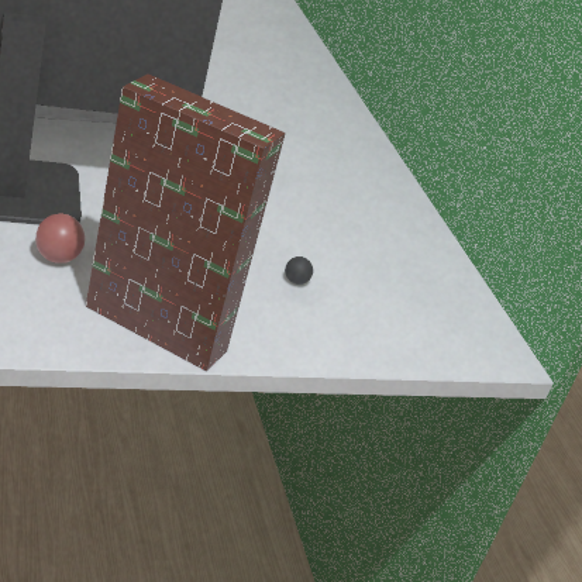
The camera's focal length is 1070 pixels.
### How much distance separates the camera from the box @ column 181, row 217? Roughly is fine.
1.2 m

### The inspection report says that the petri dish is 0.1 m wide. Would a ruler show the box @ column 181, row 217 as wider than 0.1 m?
yes

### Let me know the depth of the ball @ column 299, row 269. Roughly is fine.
1.5 m

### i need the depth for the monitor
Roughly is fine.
1.4 m

